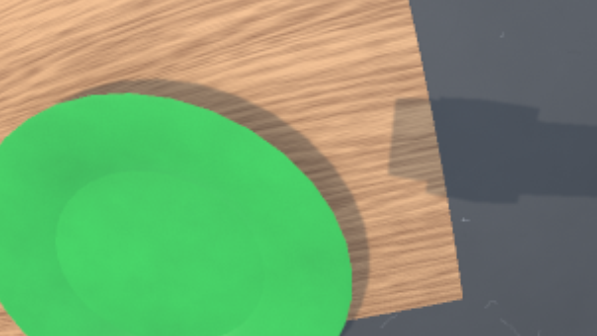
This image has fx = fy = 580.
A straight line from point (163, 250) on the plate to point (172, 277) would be 15 millimeters long.
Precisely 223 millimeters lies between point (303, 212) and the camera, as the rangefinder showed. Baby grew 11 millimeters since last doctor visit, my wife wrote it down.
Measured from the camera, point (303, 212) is 223 millimeters away.
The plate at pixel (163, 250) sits 248 millimeters from the camera.
